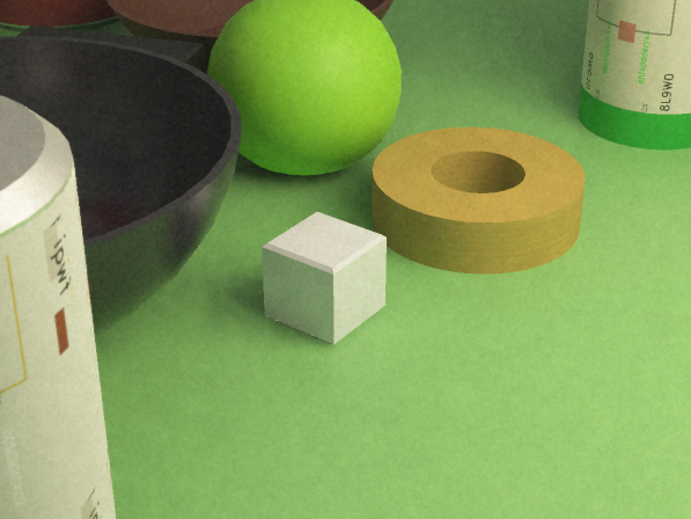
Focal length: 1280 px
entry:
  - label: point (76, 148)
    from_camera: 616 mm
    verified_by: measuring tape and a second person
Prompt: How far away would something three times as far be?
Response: 1848 mm

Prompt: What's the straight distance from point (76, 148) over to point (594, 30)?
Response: 280 mm

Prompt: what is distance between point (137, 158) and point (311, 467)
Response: 204 mm

